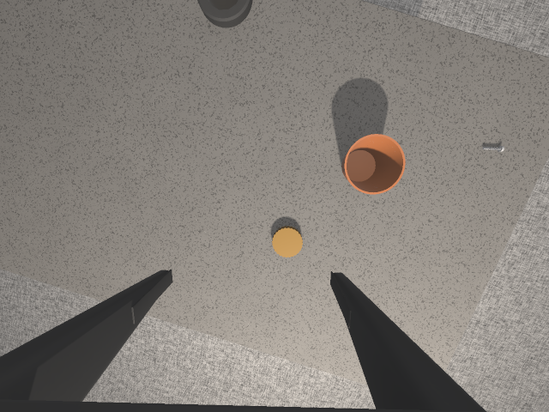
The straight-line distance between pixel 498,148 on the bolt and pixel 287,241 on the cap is 0.394 m.
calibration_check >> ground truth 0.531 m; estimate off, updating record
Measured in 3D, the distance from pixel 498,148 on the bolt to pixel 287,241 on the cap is 0.531 m.
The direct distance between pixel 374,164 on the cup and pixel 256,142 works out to 0.288 m.
